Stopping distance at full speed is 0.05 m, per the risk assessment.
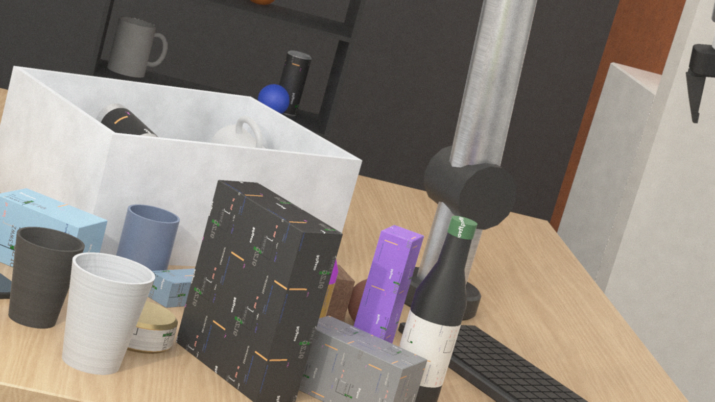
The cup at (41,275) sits 1.75 m from the camera.
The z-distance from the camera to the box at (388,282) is 1.82 m.
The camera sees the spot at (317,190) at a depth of 2.22 m.
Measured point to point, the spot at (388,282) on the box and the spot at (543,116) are 3.08 m apart.
